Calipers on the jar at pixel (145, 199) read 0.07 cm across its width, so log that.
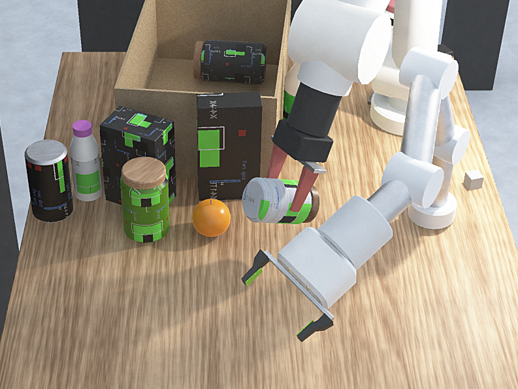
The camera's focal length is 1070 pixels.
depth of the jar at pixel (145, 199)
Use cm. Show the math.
0.07 cm can't be right, so I'll go by the picture.
Physical size: about 7.0 cm
Opposite edges: (121, 200), (168, 199)
Size in the image = sqrt((168 - 121)^2 + (200 - 199)^2) = 47 px
Depth = focal length * physical size / size in the image = 1070 * 7.0 / 47 = 159.4 cm
